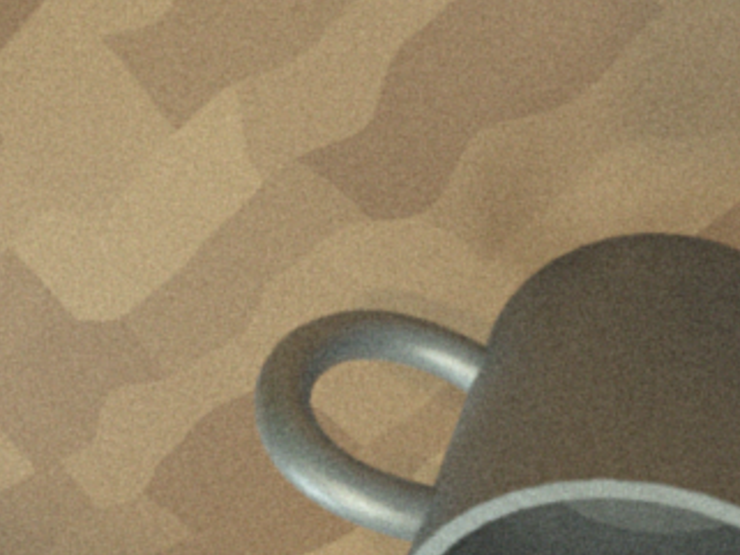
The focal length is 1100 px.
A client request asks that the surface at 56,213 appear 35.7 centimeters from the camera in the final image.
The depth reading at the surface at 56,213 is 25.6 centimeters.
